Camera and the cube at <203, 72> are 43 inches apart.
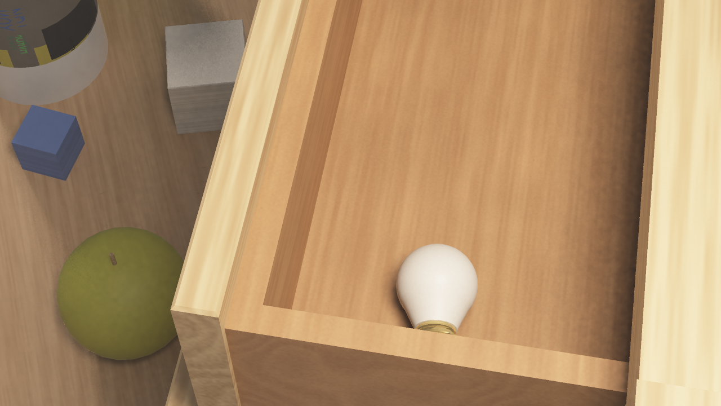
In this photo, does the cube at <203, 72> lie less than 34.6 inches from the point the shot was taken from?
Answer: No.
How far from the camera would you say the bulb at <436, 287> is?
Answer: 19.3 inches.
